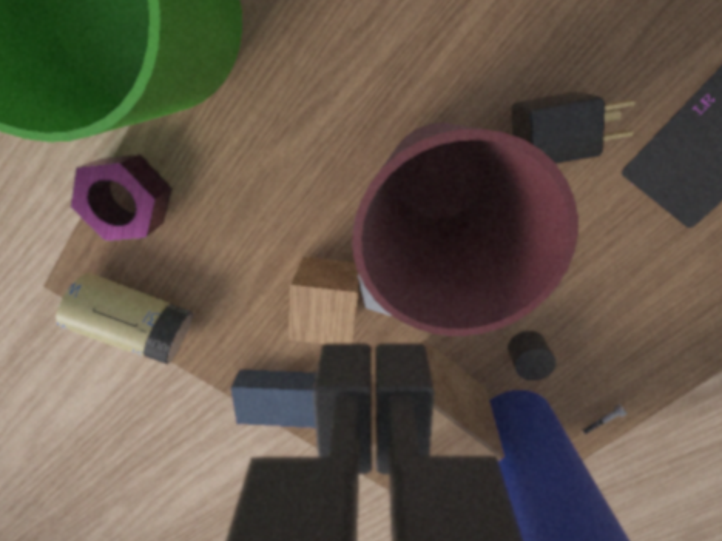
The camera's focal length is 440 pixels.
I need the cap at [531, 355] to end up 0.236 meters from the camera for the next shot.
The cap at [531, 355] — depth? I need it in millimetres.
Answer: 248
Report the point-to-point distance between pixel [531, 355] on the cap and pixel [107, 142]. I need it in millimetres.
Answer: 257
